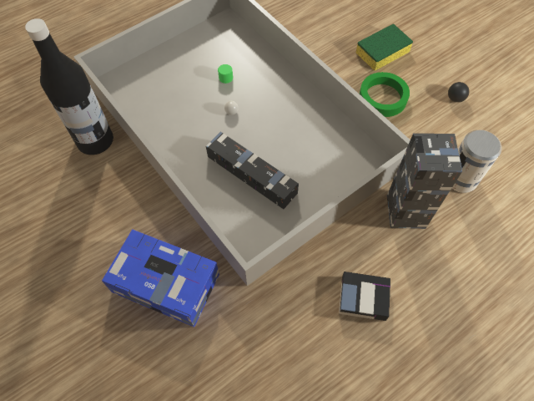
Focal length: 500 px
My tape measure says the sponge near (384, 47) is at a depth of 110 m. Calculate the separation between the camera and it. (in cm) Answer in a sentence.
110 m can't be right. It looks like about 111.4 centimeters.
